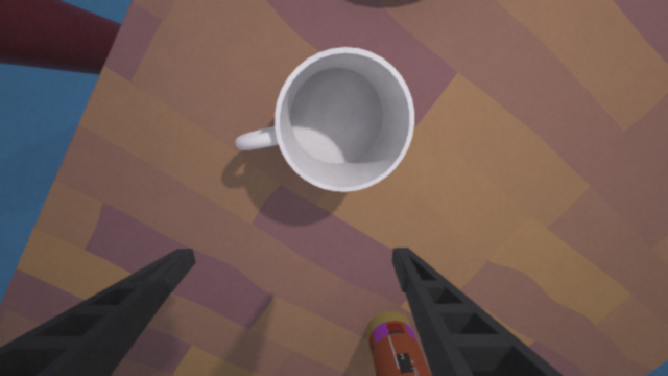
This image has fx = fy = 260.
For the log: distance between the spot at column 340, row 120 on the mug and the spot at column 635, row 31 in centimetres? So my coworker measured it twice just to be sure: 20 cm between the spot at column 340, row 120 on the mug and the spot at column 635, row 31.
20 cm
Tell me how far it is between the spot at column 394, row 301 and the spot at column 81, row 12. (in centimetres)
41.1 cm
